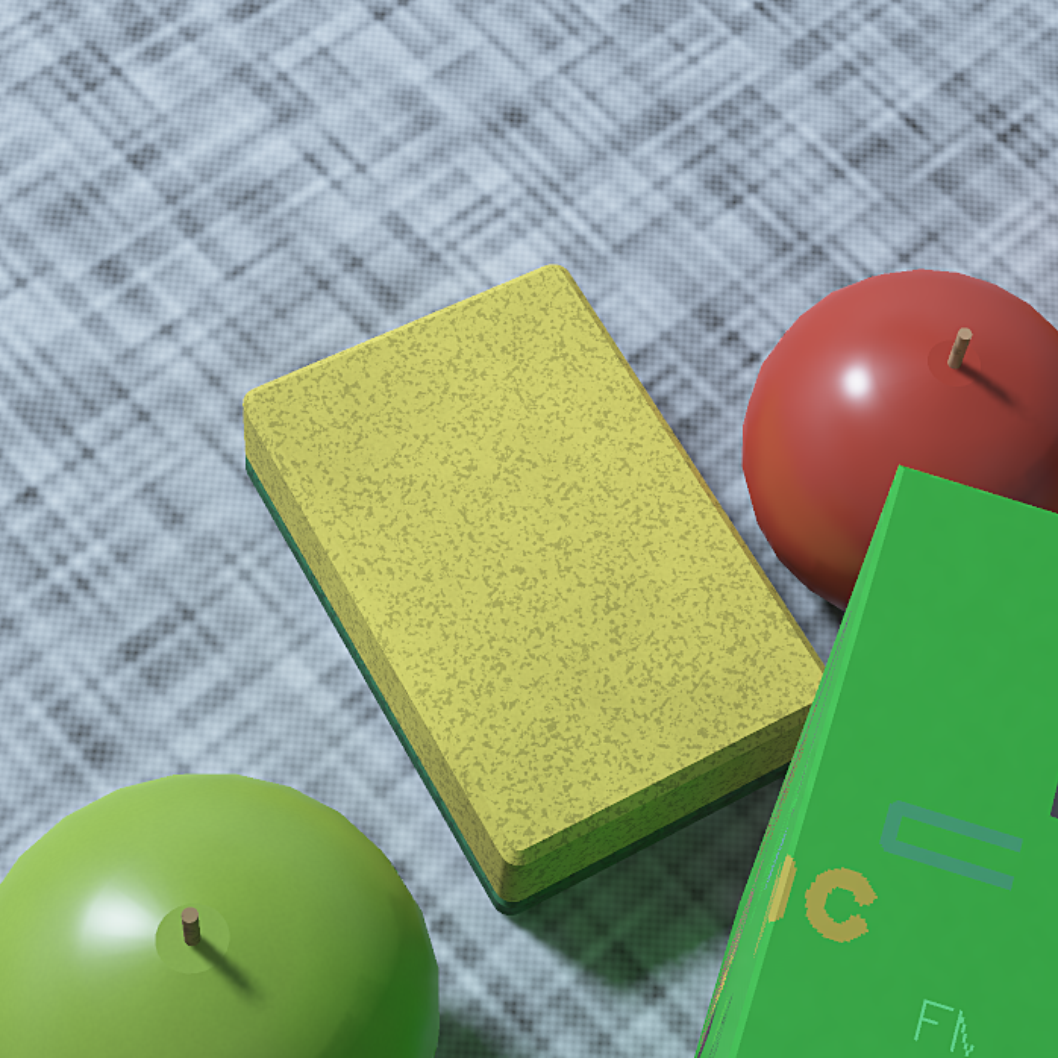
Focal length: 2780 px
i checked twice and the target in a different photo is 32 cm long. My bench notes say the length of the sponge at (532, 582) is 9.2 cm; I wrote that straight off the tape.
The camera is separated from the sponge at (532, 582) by 42.6 cm.
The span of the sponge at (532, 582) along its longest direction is 9.2 cm.
